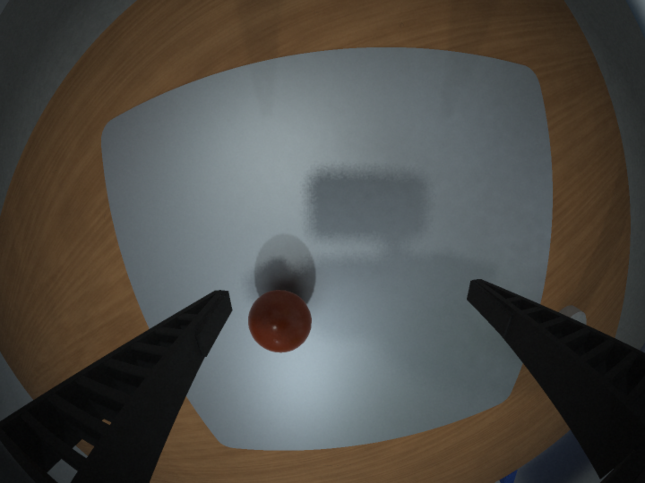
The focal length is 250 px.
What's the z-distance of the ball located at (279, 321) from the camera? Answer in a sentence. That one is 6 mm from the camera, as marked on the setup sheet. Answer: That 6 mm doesn't fit this picture. I'd estimate 142 mm.
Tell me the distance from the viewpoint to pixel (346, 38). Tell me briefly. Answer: 135 mm or so.
